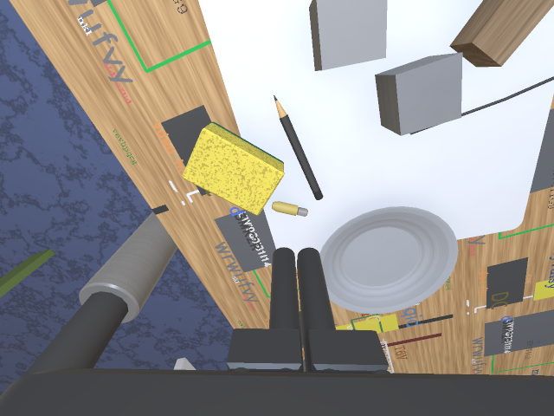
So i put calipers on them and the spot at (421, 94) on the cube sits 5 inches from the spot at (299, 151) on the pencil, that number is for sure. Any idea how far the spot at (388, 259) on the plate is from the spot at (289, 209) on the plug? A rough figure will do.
7 inches

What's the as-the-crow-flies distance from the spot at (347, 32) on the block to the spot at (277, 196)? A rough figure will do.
7 inches

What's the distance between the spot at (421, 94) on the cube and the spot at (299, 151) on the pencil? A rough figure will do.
5 inches

